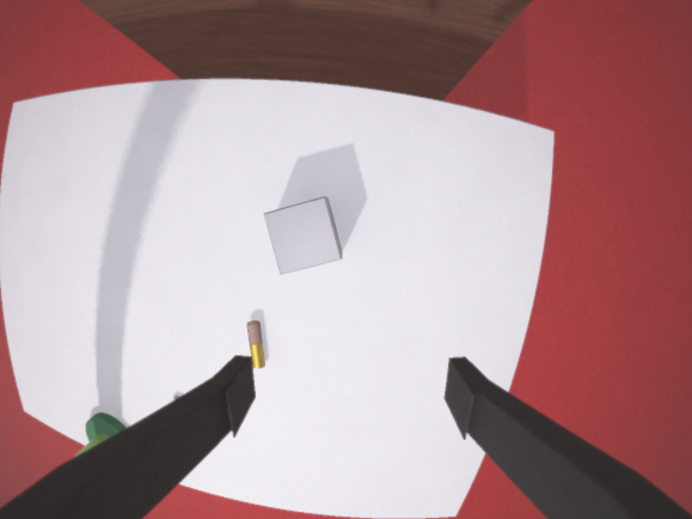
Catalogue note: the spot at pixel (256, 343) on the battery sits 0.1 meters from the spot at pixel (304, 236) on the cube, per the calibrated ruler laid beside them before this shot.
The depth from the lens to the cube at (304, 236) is 0.21 meters.
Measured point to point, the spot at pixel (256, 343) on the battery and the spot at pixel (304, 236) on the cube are 0.1 meters apart.
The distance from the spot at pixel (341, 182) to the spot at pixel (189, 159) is 0.12 meters.
